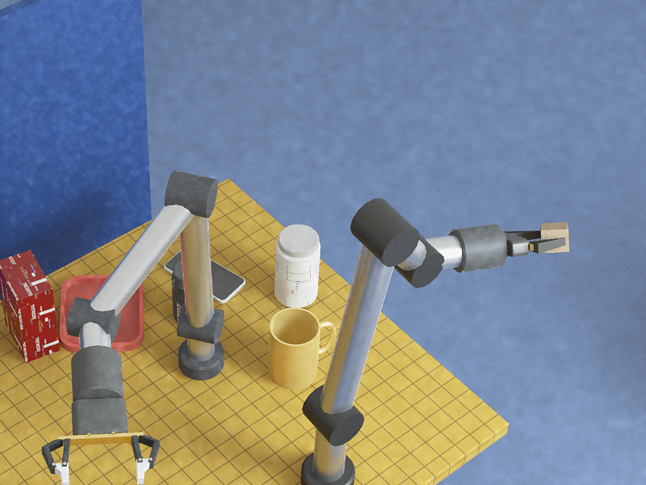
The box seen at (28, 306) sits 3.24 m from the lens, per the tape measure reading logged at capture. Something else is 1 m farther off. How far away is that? 4.24 m
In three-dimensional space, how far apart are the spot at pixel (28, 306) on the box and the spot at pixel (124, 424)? 0.55 m
